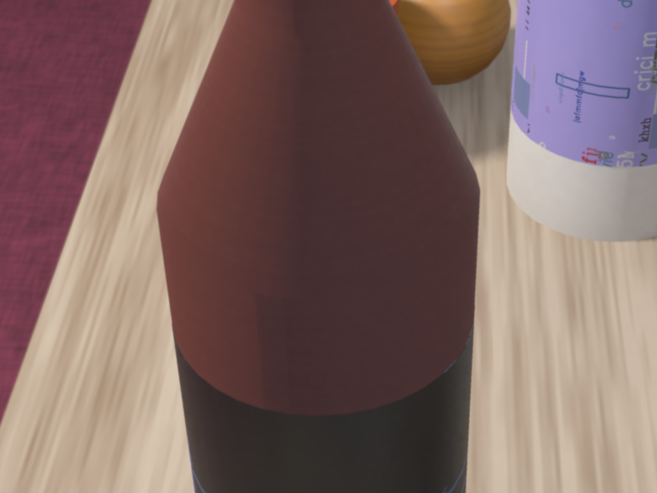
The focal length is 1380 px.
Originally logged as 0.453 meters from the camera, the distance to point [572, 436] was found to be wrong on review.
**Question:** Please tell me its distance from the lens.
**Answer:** about 0.513 meters

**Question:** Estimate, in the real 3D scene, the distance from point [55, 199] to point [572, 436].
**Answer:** about 1.244 meters

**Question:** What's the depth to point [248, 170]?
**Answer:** about 0.292 meters

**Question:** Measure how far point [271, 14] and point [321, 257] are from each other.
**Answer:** about 0.052 meters

